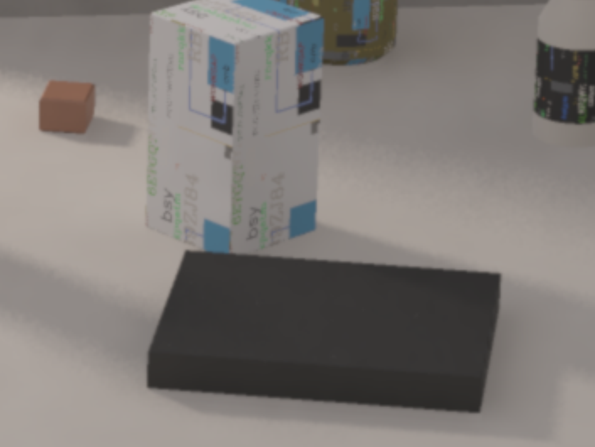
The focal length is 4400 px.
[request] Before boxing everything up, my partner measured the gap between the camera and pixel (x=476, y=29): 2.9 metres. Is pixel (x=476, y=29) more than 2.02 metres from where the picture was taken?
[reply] Yes.
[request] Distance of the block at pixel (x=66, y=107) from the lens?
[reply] That's 2.68 metres.
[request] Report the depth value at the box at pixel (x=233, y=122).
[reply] The camera is 2.48 metres from the box at pixel (x=233, y=122).
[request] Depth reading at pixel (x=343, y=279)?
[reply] 2.43 metres.
